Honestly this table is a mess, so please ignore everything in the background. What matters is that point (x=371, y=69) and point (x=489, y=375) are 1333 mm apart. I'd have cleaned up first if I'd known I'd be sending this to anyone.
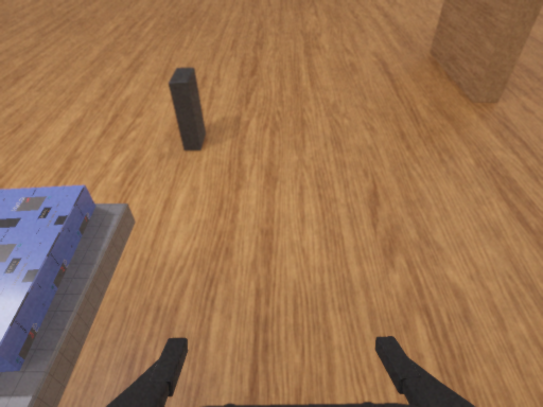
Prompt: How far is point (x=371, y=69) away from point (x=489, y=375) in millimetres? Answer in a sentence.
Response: Between point (x=371, y=69) and point (x=489, y=375), the distance is 1333 mm.

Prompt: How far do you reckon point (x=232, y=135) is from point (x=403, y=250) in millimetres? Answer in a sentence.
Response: The segment joining point (x=232, y=135) and point (x=403, y=250) has a length of 680 mm.

